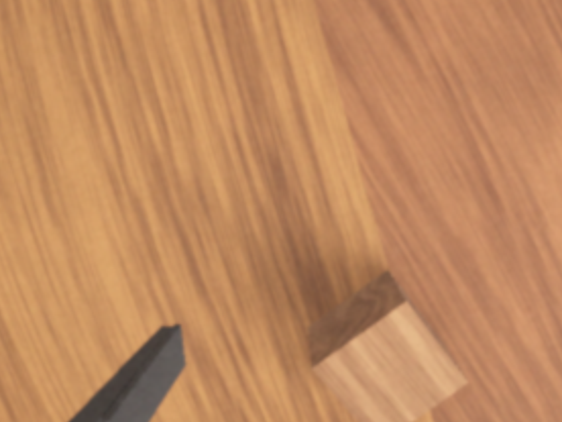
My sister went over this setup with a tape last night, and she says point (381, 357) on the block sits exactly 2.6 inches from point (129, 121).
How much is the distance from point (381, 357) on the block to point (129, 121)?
2.6 inches
